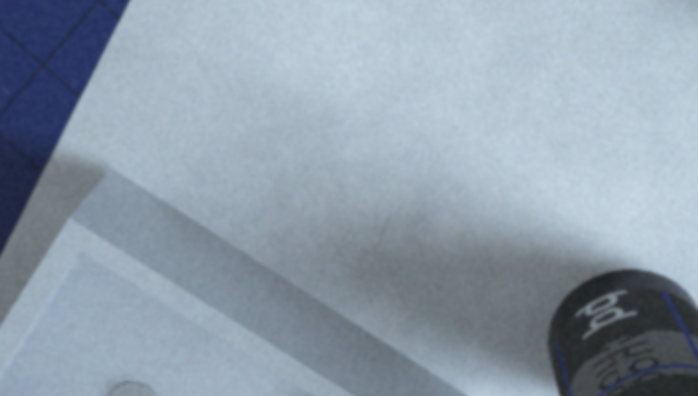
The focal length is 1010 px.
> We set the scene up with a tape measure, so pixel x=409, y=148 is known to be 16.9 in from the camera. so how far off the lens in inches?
16.9
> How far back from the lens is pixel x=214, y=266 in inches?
16.7
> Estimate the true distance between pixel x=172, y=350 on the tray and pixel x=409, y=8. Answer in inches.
7.5
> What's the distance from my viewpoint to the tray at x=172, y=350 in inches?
18.4
